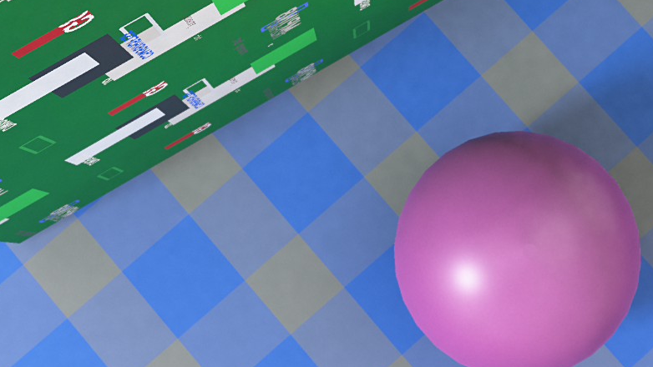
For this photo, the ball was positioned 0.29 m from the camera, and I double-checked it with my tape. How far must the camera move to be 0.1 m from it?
0.19 m

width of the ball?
Roughly 0.055 m

